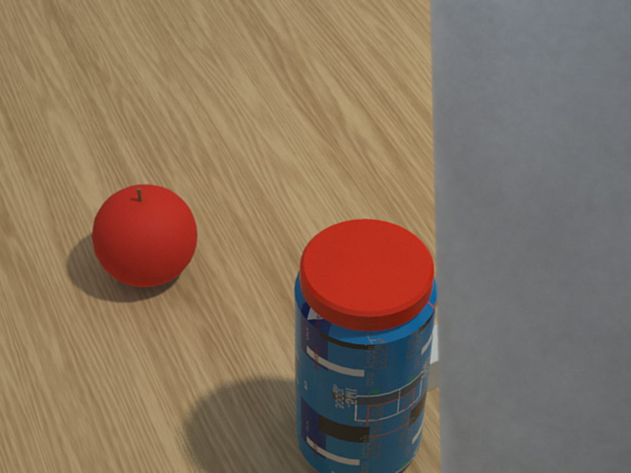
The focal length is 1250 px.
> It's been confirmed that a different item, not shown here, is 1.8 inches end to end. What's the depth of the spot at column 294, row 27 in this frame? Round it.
41 inches
